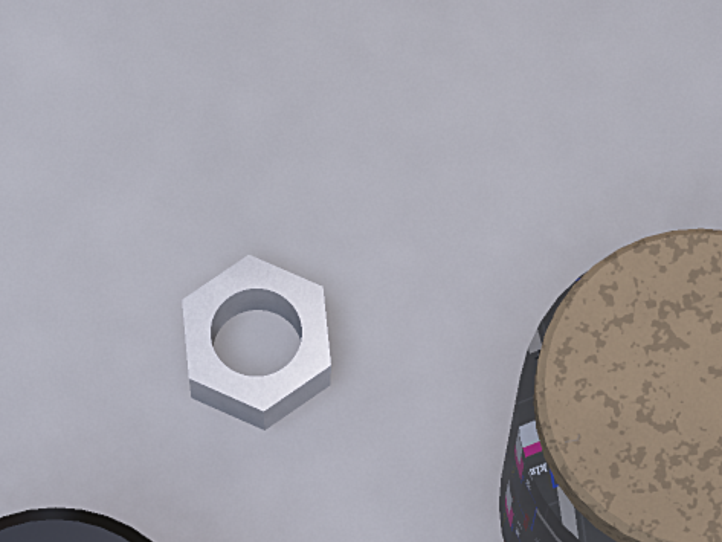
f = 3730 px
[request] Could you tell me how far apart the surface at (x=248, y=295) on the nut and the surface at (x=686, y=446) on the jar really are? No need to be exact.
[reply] 17 centimeters
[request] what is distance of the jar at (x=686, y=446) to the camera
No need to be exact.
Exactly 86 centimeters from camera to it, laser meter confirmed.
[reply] 86 centimeters
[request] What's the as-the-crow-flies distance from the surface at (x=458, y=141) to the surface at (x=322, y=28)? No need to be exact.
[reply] 5 centimeters
